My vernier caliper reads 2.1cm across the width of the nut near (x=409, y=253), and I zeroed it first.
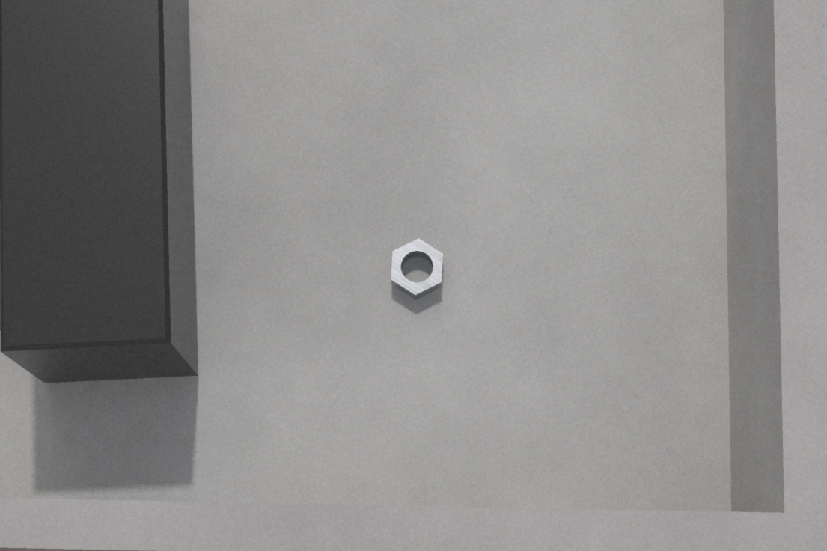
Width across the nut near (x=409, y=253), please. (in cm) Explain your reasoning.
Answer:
True size ≈ 2.1 cm (given)
Answer: 2.1 cm
